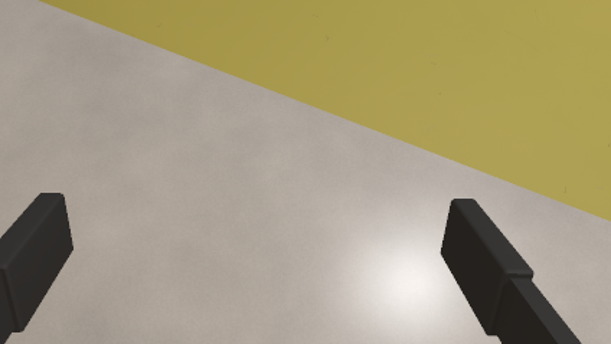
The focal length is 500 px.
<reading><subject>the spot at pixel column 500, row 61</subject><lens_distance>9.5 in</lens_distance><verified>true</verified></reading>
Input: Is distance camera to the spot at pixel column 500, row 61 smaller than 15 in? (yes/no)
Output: yes
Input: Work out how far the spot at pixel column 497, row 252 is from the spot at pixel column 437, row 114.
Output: about 5.3 in
